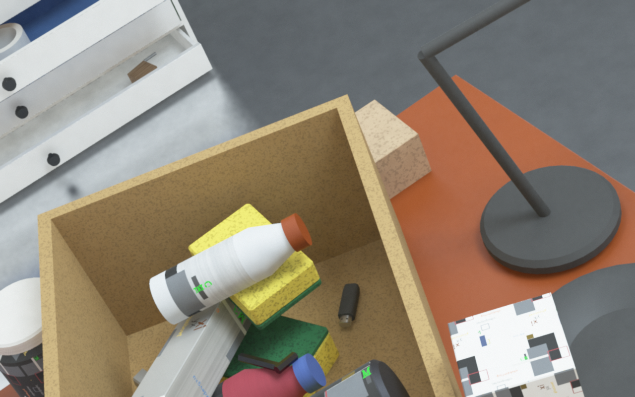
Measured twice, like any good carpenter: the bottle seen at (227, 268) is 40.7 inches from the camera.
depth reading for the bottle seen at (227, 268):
40.7 inches
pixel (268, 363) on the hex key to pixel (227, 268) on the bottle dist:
3.2 inches
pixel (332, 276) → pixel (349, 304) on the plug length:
2.1 inches
